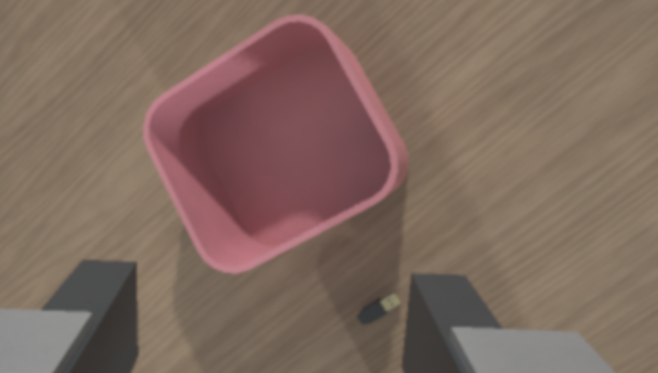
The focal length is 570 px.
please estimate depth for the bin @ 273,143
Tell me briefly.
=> 42.3 cm from the camera.
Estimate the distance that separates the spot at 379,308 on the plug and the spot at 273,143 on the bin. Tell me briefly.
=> Around 14 cm, point to point.
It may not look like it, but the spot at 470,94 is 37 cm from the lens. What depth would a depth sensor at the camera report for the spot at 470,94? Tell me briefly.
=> From what you told me, 37 cm.
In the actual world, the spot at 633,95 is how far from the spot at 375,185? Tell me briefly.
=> I get 16.1 cm.
